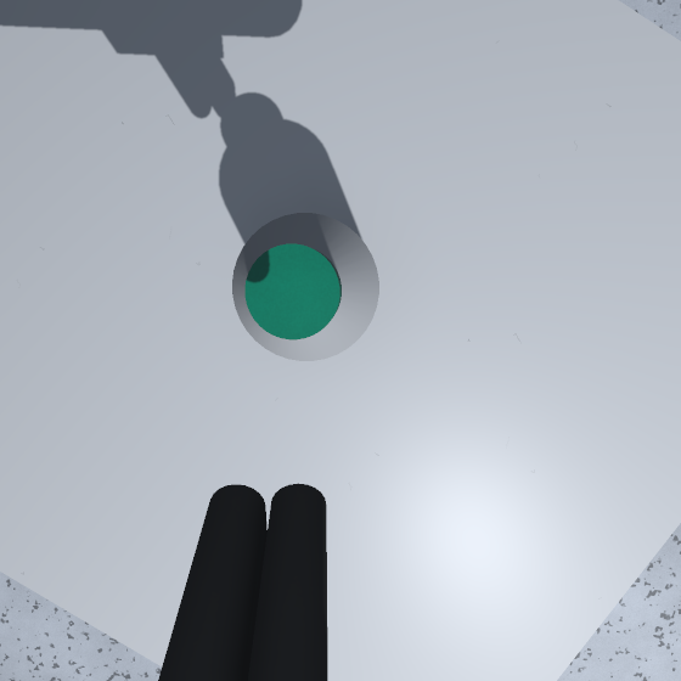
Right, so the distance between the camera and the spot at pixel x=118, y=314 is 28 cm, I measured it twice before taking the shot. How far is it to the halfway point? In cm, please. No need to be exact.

14

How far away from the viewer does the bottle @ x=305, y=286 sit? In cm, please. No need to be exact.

16

